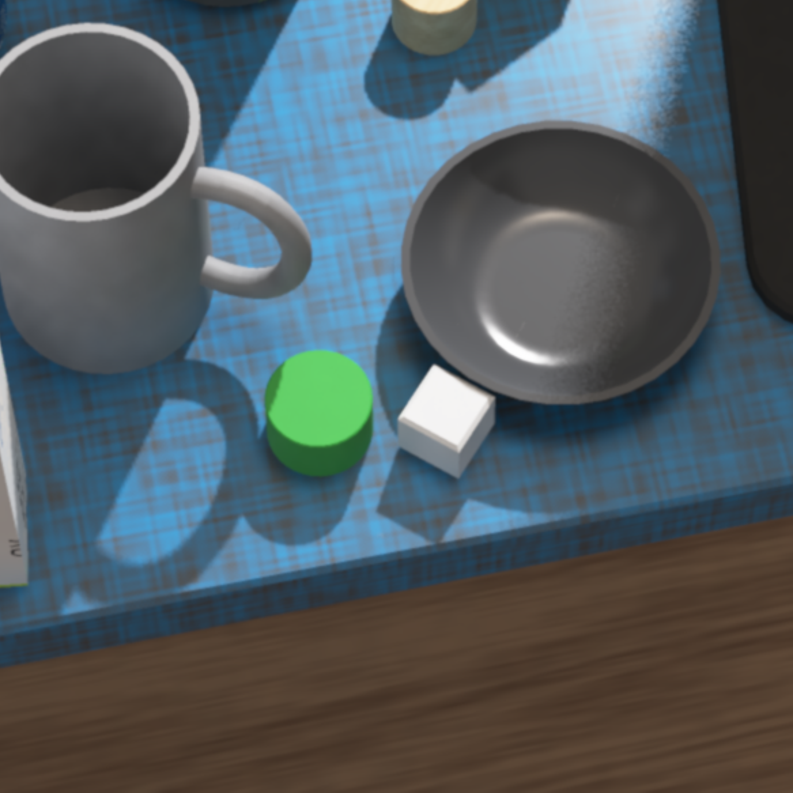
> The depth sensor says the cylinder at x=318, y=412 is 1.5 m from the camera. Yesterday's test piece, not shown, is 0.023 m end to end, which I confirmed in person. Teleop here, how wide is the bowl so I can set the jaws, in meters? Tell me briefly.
0.1 m wide.
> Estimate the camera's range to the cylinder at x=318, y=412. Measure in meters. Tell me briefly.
The depth is 1.5 m.
